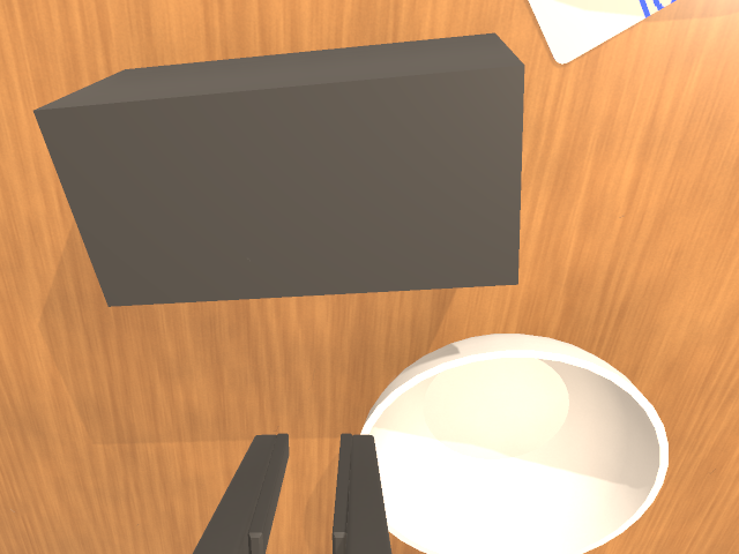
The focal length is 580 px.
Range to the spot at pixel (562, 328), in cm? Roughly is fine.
23 centimetres
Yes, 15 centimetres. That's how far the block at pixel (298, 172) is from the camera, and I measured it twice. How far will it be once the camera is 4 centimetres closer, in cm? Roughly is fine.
11 centimetres
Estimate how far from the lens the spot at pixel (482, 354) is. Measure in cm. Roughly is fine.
19 centimetres
